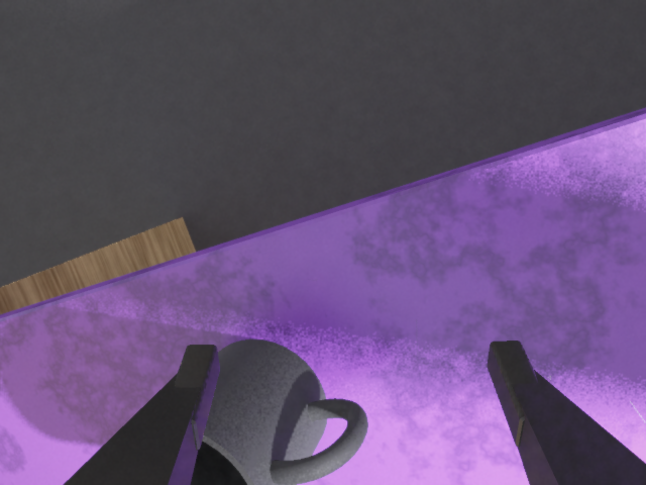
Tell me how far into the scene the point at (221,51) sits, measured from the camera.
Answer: 1.05 meters
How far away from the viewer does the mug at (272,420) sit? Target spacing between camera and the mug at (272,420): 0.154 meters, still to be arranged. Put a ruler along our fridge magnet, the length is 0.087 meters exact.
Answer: 0.271 meters
